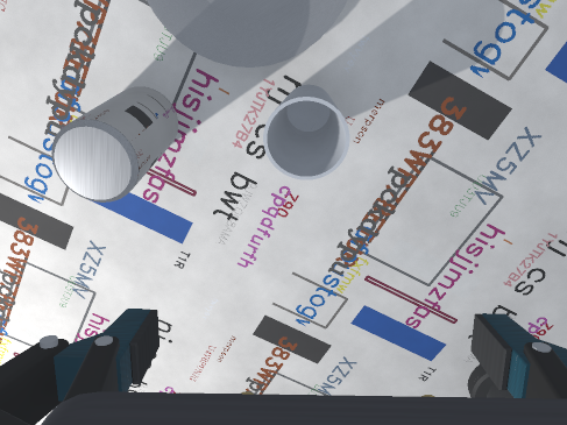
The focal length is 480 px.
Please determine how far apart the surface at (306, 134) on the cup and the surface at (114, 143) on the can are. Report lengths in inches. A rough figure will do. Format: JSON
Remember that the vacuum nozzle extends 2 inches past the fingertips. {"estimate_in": 7}
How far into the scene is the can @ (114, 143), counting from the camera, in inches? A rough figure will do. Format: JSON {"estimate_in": 14}
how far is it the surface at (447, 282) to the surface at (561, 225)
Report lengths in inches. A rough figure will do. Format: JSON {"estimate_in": 5}
